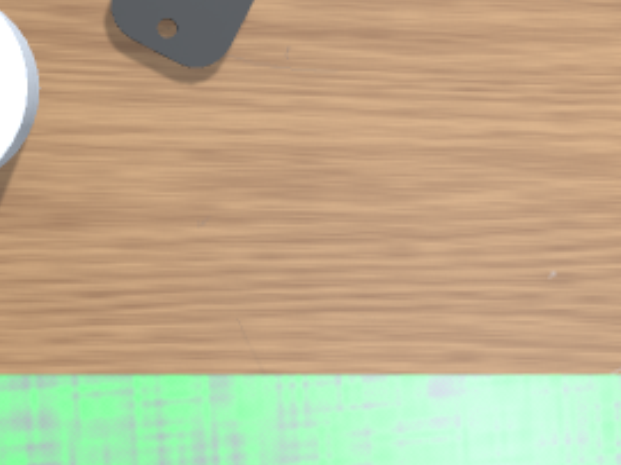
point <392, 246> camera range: 25.7 cm
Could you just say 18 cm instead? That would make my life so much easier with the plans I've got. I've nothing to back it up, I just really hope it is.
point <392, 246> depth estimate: 25.7 cm
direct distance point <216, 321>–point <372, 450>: 4.3 cm
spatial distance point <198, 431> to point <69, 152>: 6.3 cm
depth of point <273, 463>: 25.9 cm
